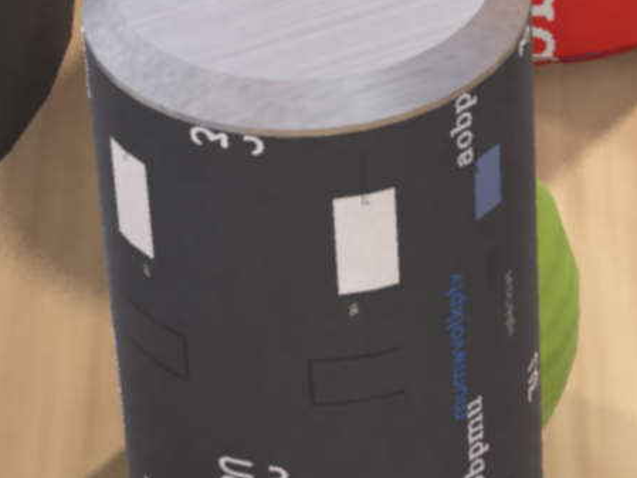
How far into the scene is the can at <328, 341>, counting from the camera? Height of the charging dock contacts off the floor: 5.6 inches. roughly 19.4 inches
